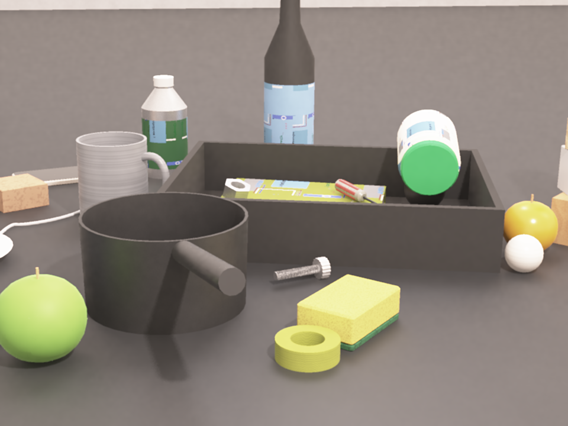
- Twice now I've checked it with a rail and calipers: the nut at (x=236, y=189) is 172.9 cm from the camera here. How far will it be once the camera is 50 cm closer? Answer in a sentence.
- It works out to 122.9 cm.
